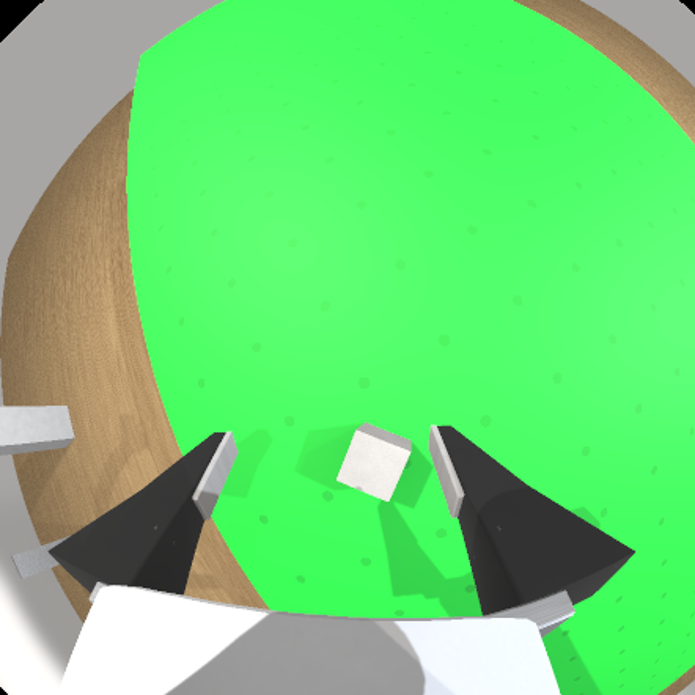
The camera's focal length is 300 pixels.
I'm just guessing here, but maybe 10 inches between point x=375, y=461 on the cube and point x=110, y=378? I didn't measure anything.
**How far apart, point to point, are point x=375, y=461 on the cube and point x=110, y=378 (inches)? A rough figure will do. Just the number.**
73

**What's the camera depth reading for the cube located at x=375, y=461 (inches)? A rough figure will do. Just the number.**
6

